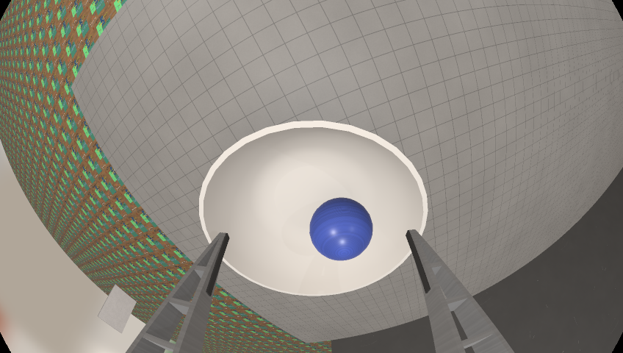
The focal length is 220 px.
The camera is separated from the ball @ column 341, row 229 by 0.122 meters.
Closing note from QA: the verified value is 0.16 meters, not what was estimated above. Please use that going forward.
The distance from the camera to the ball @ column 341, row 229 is 0.16 meters.
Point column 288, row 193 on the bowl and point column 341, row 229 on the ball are 0.069 meters apart.
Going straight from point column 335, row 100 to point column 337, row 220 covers 0.095 meters.
